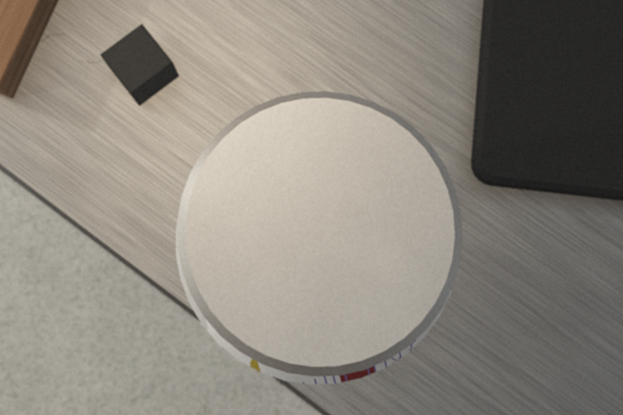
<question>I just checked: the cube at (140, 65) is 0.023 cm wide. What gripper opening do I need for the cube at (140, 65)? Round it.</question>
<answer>Roughly 2 cm. The 0.023 cm figure must have the wrong number or unit.</answer>
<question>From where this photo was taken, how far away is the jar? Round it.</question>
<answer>19 cm</answer>
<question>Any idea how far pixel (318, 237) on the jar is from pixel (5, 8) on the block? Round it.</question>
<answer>20 cm</answer>
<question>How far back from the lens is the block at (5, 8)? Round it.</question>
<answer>34 cm</answer>
